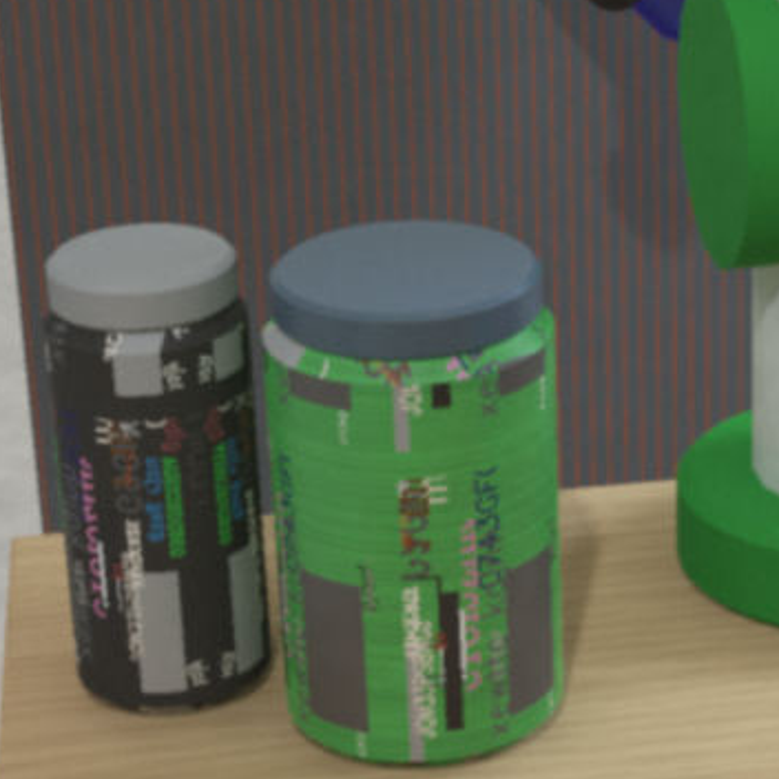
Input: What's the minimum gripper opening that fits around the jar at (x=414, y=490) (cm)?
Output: 8.3 centimetres
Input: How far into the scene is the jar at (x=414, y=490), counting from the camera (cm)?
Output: 83.1 centimetres
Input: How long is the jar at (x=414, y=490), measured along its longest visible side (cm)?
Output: 16.3 centimetres
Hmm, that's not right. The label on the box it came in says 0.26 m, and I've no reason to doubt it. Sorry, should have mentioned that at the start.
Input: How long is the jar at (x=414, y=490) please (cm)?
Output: 26 centimetres
